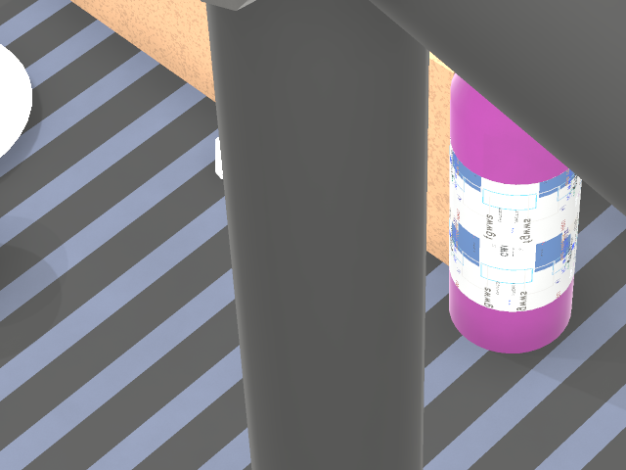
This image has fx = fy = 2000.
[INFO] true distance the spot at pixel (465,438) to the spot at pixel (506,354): 68 mm
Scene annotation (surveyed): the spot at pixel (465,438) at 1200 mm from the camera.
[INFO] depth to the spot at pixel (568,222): 1172 mm
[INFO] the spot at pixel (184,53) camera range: 1395 mm
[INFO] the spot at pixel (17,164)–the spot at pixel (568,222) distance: 406 mm
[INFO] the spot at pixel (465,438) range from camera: 1200 mm
